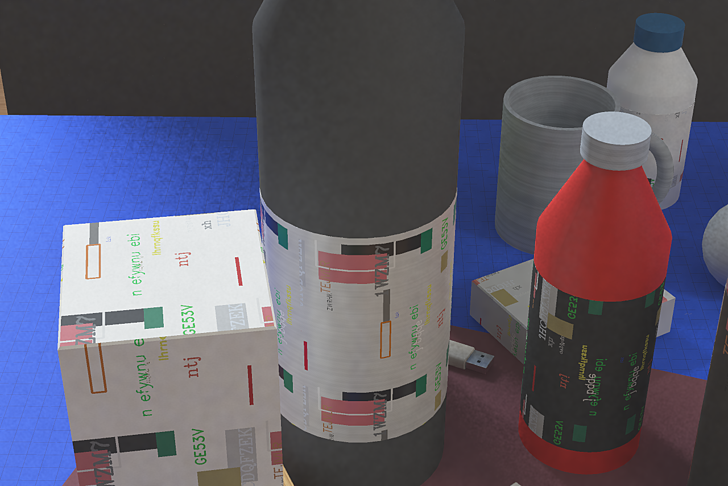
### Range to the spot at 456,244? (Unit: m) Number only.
0.83

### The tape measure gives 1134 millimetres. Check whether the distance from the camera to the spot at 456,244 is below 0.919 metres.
no

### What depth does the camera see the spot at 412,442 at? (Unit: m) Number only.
0.86

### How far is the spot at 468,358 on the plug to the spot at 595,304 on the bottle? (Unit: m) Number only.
0.187

